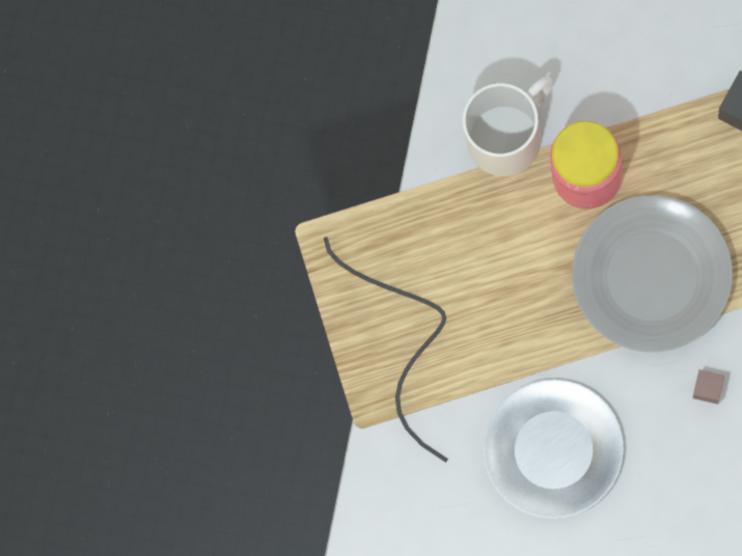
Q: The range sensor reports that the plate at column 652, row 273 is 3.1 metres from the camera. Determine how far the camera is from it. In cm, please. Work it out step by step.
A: Distance from the camera = 310.0 cm (from the question)
So the depth is 310.0 cm.
